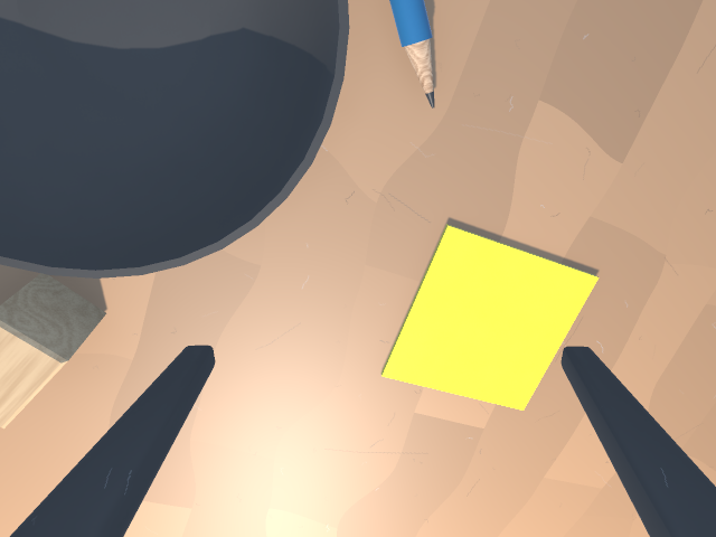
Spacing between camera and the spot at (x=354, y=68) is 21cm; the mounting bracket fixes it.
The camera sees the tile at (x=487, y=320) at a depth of 26cm.
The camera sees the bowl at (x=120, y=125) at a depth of 21cm.
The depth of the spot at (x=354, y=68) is 21cm.
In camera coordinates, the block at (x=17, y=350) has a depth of 20cm.
